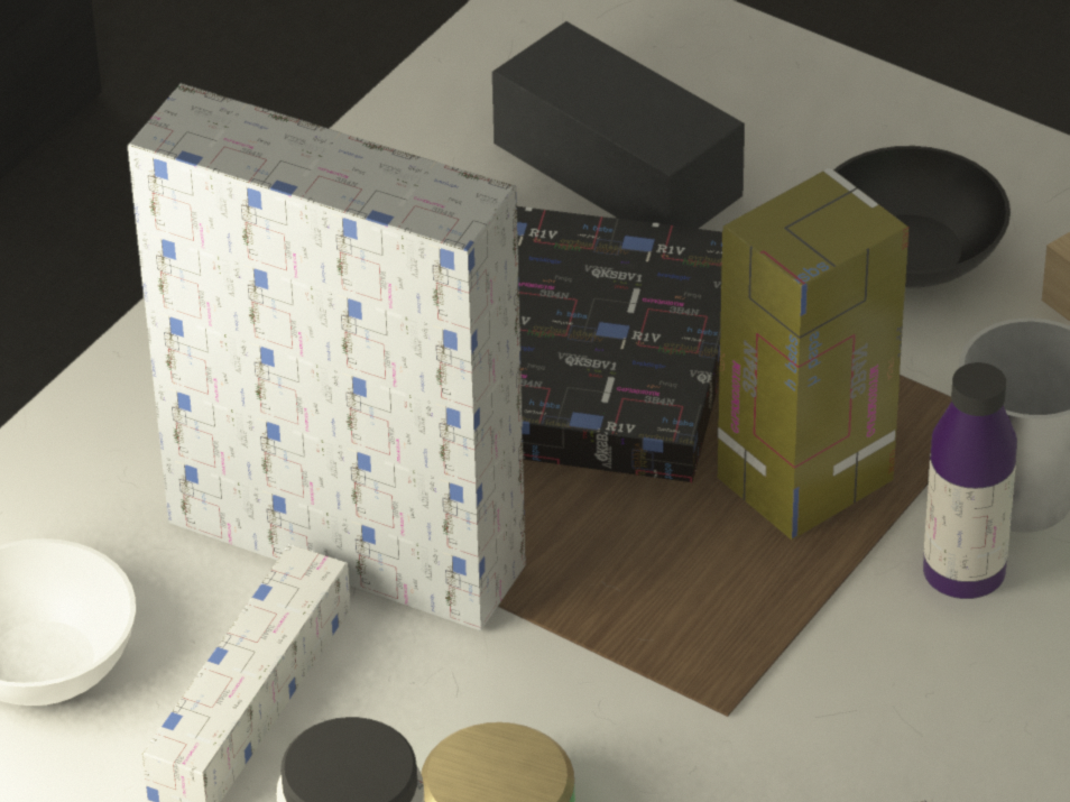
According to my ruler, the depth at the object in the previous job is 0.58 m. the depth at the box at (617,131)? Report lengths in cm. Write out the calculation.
Actual size ≈ 9.1 cm
Endpoints: (582, 195), (653, 70)
Size in pixels = √((653 - 582)² + (195 - 70)²) = 144 px
Focal length ≈ 4280 px
Distance = focal length × actual size / size in pixels = 4280 × 9.1 / 144 = 270.5 cm
